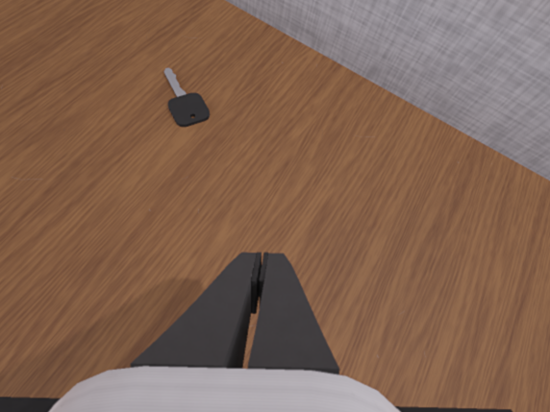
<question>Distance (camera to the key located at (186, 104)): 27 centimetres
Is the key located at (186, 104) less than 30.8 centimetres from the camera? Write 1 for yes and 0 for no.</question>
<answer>1</answer>
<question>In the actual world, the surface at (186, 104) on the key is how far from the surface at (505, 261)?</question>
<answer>26.6 centimetres</answer>
